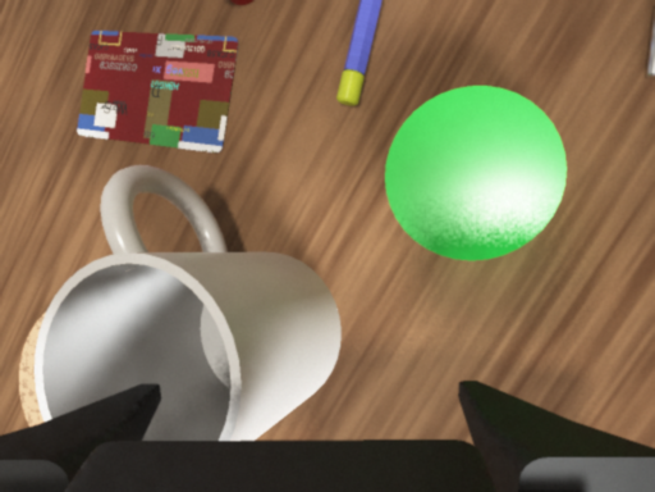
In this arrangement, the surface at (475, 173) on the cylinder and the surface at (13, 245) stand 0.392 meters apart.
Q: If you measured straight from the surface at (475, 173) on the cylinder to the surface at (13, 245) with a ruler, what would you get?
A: 0.392 meters
